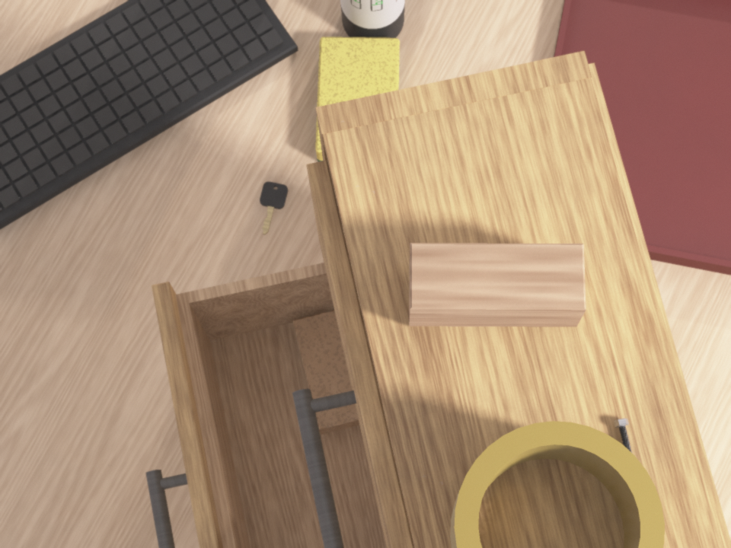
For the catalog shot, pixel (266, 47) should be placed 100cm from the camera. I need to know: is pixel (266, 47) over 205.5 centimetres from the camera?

Nope

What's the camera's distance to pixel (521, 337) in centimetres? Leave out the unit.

72.9

